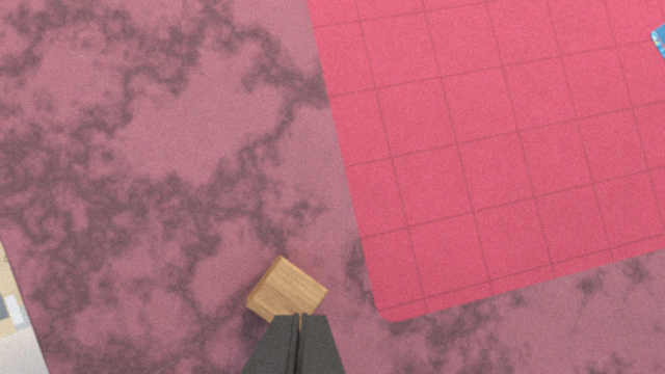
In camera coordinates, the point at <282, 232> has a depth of 23.1 centimeters.
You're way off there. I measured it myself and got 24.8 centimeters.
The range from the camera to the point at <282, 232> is 24.8 centimeters.
